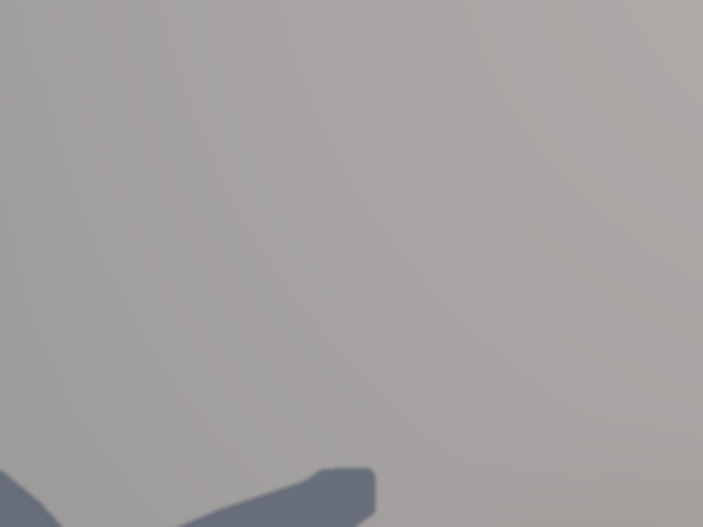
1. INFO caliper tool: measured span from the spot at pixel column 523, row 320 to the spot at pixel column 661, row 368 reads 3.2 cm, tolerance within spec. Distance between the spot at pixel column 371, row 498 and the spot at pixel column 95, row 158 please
9.5 cm
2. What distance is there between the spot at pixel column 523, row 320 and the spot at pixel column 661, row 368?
3.2 cm
